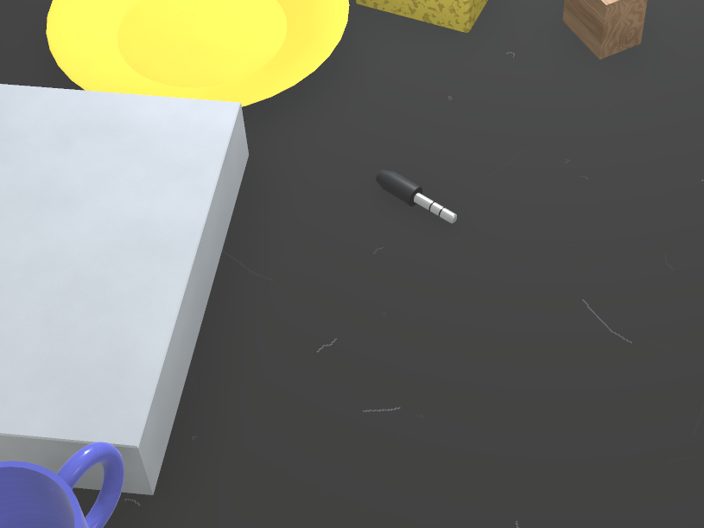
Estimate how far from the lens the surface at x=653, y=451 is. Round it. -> It's 27 in away.
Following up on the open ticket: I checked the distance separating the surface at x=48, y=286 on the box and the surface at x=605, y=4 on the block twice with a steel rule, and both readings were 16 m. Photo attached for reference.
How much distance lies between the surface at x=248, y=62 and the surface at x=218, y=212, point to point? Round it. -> Estimated: 6 in.
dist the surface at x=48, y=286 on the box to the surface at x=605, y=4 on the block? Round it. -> That 16 m doesn't fit this picture. I'd estimate 16 in.
